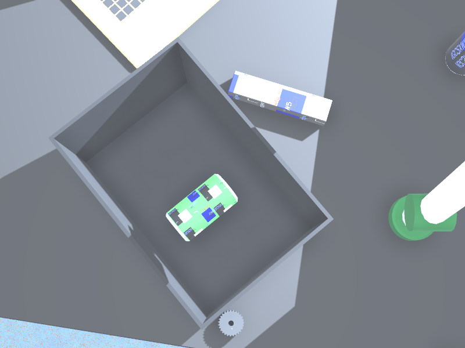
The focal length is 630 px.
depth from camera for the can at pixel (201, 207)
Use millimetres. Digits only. 1124
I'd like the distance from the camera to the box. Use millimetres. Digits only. 1188
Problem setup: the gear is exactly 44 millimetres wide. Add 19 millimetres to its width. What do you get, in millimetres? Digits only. 63
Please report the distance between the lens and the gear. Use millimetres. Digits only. 1141
